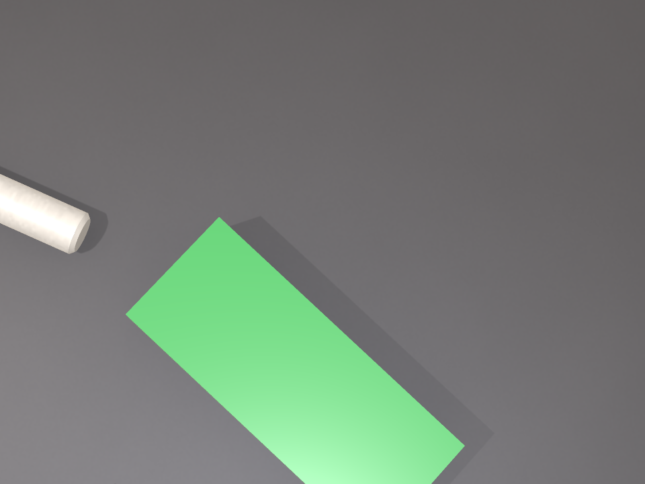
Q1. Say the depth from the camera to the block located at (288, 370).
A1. Approximately 233 mm.

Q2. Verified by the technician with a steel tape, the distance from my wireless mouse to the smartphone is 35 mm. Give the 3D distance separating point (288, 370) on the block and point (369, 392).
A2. Approximately 16 mm.

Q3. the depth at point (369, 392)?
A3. Approximately 233 mm.

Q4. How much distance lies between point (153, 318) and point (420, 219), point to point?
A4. Approximately 61 mm.

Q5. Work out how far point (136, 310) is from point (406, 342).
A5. Approximately 57 mm.

